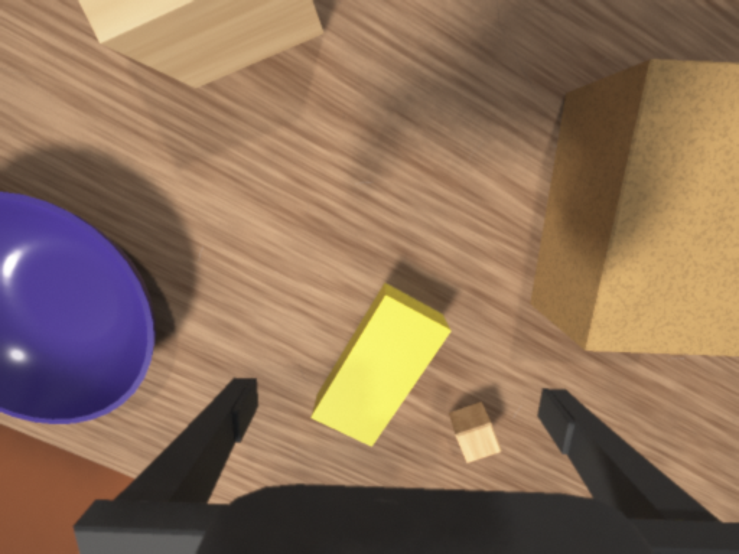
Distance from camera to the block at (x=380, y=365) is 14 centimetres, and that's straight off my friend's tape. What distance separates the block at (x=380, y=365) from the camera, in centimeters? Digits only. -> 14
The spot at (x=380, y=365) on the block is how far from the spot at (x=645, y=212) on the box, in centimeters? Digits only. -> 9.6
